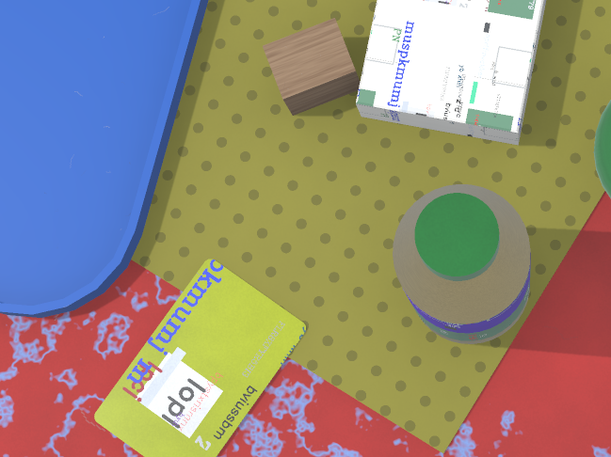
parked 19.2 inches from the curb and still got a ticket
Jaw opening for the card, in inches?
2.1 inches
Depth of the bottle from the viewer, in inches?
24.5 inches
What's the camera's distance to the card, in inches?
30 inches
